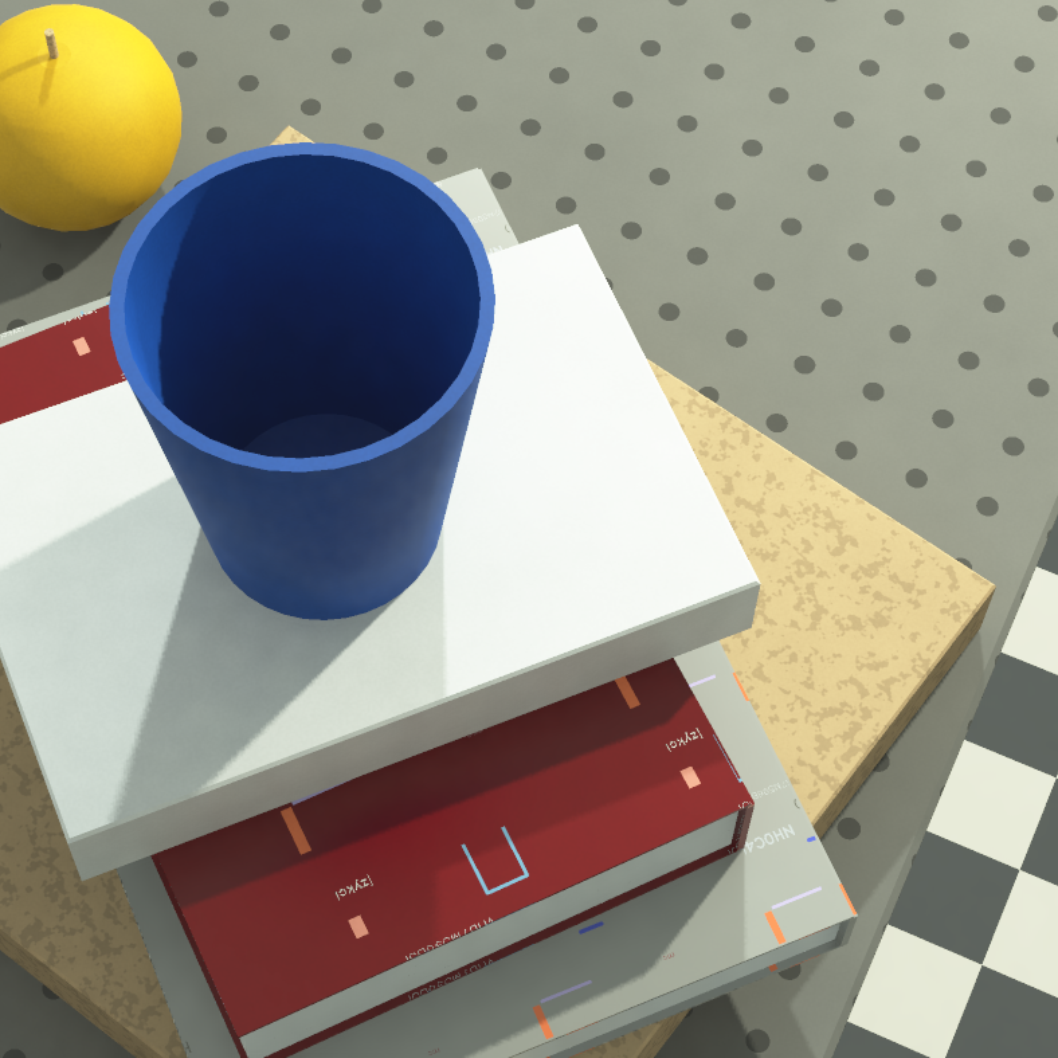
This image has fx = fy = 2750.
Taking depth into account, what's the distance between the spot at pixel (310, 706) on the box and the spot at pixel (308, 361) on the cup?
78 mm
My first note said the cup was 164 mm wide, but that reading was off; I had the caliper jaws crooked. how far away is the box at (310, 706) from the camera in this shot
606 mm
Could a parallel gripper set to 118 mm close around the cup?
yep
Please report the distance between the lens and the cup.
619 mm
